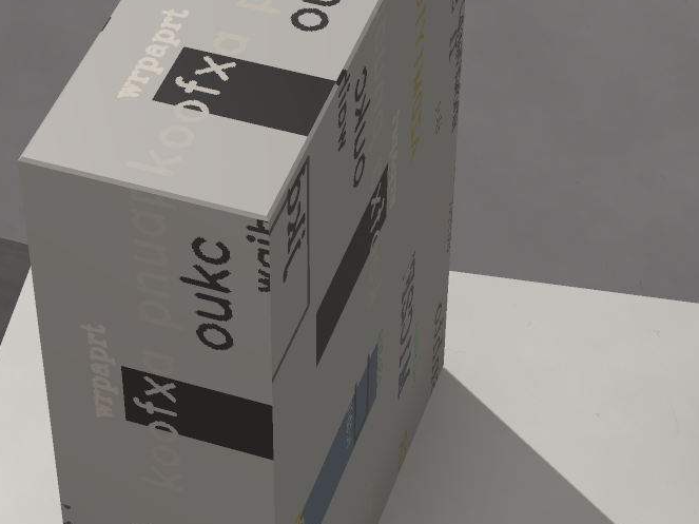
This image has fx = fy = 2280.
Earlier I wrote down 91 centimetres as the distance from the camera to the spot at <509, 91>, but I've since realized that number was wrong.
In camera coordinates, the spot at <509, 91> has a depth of 115 centimetres.
